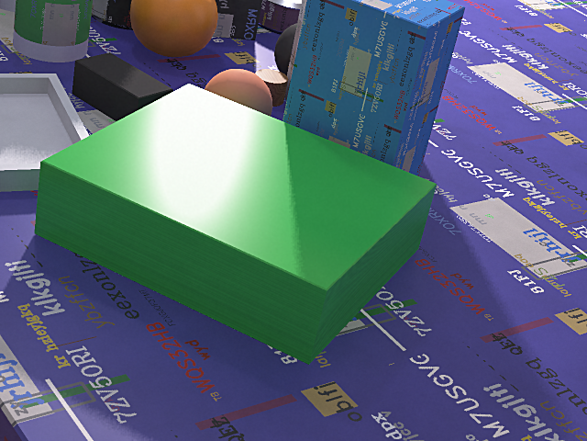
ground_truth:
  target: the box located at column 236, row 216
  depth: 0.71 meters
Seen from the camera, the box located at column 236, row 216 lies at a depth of 0.71 meters.
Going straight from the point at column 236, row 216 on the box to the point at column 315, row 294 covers 0.08 meters.
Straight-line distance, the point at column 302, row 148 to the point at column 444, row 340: 0.17 meters.
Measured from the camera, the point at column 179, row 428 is 0.62 meters away.
